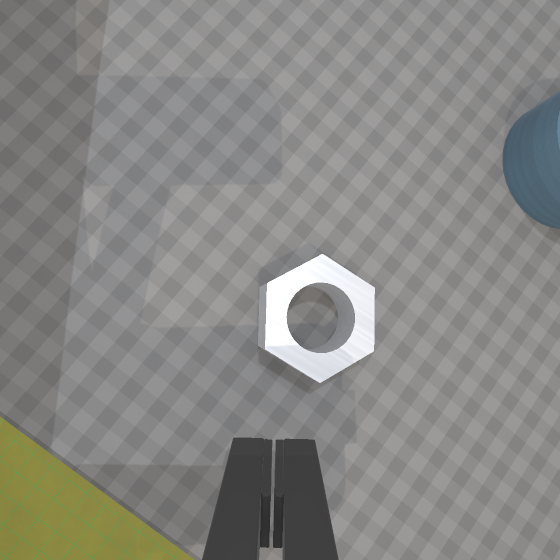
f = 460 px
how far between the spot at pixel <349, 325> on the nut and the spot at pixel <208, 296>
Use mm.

The vector from the spot at pixel <349, 325> on the nut to the spot at pixel <208, 296> has a length of 44mm.

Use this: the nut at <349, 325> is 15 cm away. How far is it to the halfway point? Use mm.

Going by the figure you gave, it's 75mm.

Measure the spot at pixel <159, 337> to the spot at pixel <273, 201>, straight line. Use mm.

The Euclidean distance from the spot at pixel <159, 337> to the spot at pixel <273, 201> measures 62mm.

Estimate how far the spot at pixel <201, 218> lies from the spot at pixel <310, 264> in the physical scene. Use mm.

The distance from the spot at pixel <310, 264> to the spot at pixel <201, 218> is 43mm.

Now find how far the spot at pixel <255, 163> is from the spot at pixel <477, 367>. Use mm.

The 3D distance between the spot at pixel <477, 367> and the spot at pixel <255, 163> comes to 112mm.

